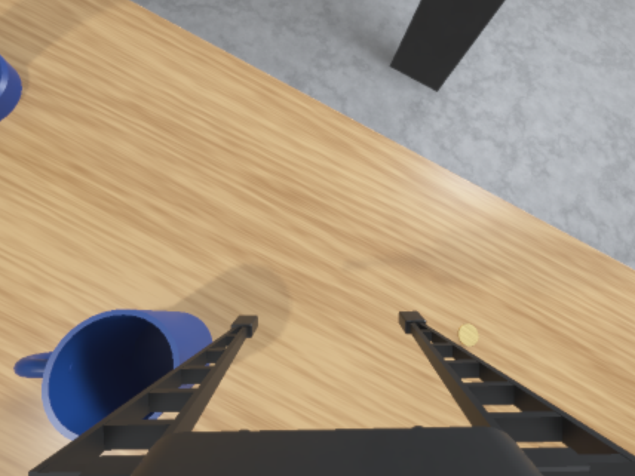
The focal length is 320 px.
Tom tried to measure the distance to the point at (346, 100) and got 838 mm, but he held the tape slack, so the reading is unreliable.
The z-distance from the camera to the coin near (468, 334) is 311 mm.
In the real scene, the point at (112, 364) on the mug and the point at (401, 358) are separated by 235 mm, point to point.
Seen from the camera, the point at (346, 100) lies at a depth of 1370 mm.
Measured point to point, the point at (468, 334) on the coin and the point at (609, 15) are 2538 mm apart.
